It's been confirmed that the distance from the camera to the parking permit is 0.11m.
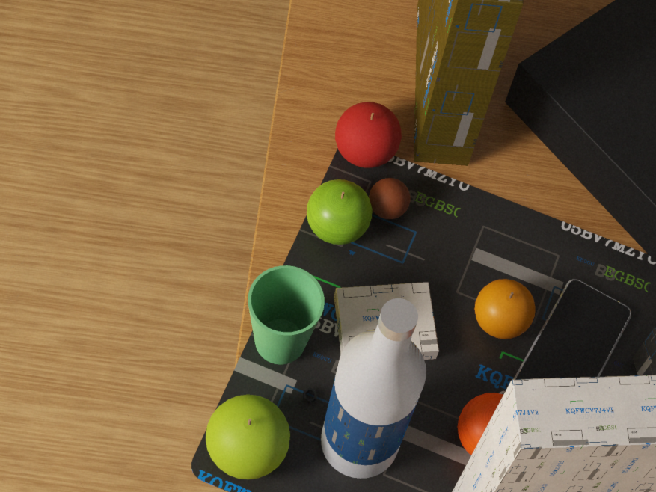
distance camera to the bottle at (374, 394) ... 1.26m
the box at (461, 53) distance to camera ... 1.42m
